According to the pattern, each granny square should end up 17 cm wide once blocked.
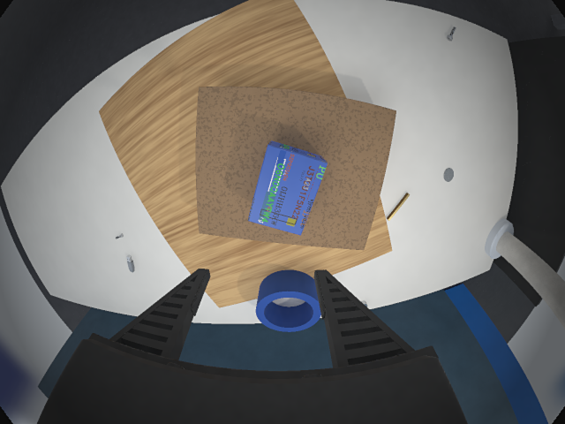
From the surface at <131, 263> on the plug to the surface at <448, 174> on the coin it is 57.1 cm.
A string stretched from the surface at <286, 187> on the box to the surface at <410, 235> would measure 24.2 cm.
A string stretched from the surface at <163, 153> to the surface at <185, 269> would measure 19.9 cm.
